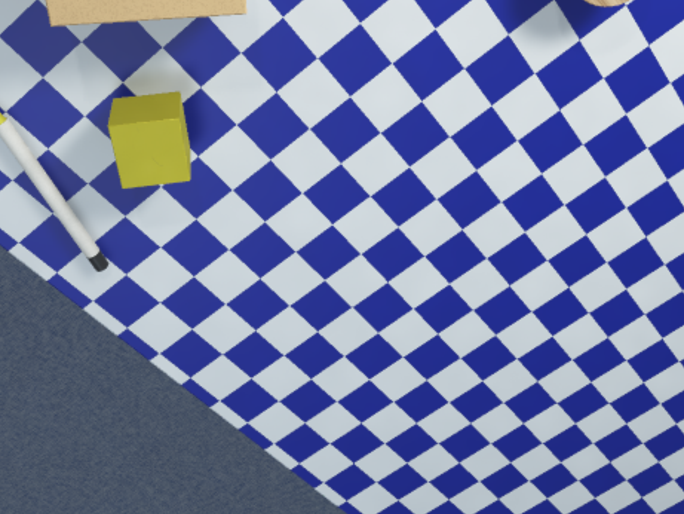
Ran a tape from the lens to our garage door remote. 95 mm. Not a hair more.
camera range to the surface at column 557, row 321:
563 mm.
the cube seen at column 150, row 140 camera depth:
422 mm.
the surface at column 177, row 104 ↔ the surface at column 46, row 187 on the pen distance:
86 mm.
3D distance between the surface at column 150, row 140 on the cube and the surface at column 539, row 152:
214 mm.
